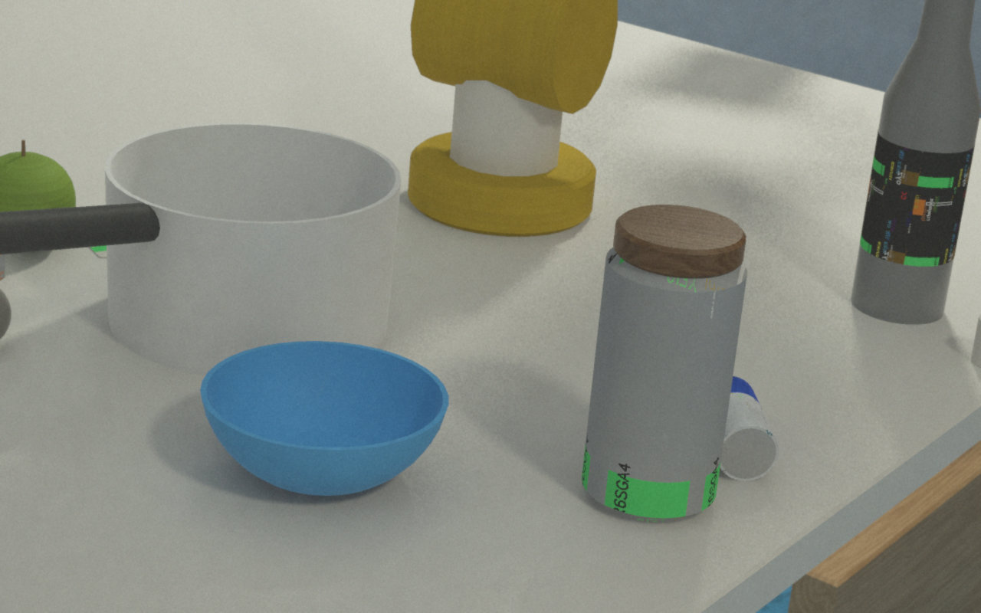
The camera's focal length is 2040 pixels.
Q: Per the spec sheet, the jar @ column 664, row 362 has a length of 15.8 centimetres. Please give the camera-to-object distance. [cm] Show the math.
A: Actual size: about 15.8 cm, as given
Edge pixels: (644, 521), (683, 206)
Size in the image = sqrt((683 - 644)^2 + (521 - 206)^2) = 317 px
Depth = focal length * actual size / size in the image = 2040 * 15.8 / 317 = 101.7 cm
